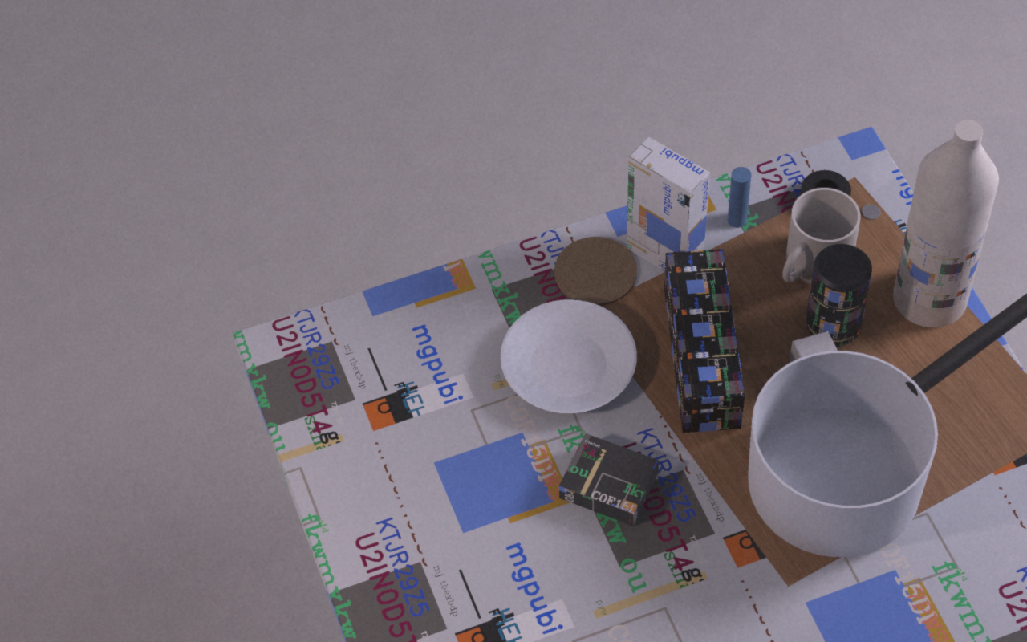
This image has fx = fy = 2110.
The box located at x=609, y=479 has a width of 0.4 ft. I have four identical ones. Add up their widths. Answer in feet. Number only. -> 1.6
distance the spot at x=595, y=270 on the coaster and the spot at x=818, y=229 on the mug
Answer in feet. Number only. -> 1.2
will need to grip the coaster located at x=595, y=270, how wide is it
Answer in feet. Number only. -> 0.4
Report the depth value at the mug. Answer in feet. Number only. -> 10.9
